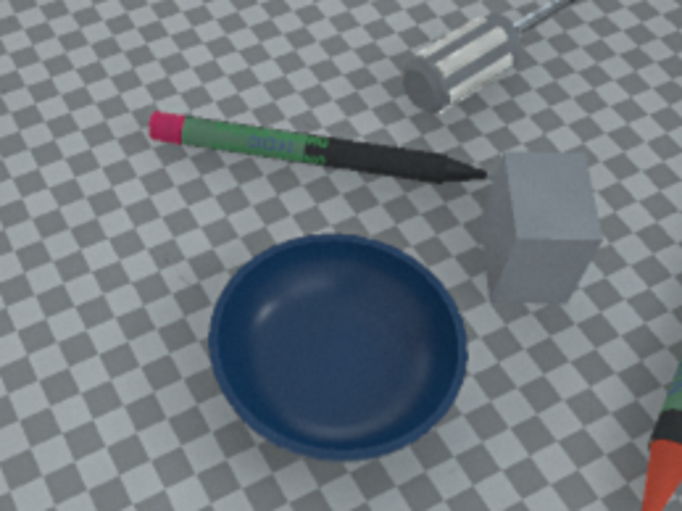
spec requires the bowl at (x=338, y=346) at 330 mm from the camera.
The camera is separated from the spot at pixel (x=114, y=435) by 288 mm.
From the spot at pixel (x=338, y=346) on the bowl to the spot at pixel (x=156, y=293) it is 68 mm.
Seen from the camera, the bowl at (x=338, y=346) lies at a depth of 310 mm.
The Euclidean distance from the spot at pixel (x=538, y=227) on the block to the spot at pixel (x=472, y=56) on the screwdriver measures 96 mm.
